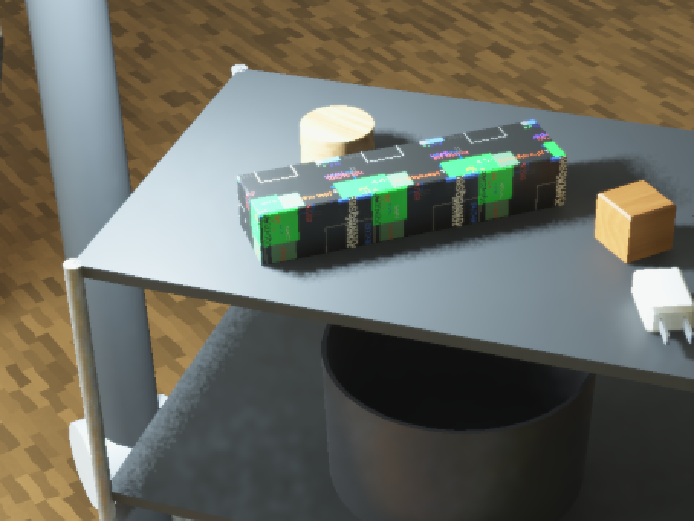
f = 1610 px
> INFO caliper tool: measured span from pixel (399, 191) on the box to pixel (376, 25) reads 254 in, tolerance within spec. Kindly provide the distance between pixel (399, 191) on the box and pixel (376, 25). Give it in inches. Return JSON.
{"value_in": 254}
